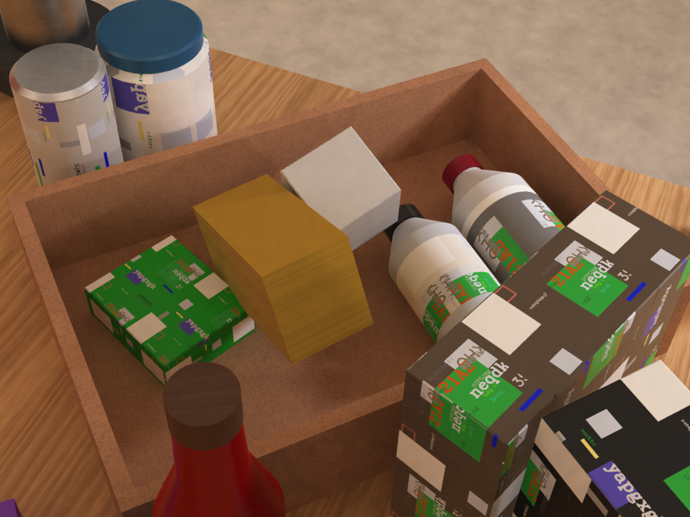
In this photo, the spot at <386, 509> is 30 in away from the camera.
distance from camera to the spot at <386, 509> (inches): 30
